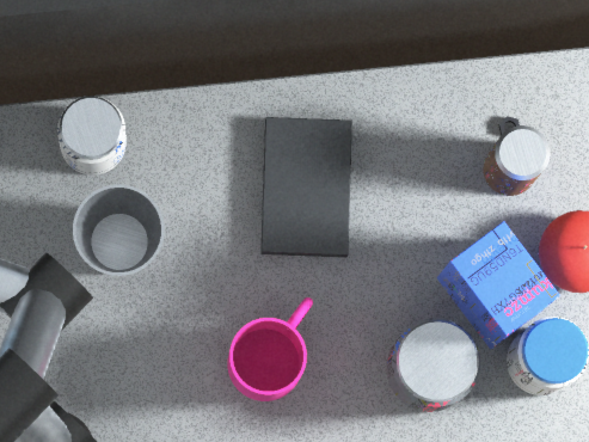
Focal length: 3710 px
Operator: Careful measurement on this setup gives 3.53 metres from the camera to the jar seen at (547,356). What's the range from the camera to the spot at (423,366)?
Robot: 3.55 metres
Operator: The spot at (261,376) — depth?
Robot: 3.65 metres
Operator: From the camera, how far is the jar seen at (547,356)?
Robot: 3.53 metres
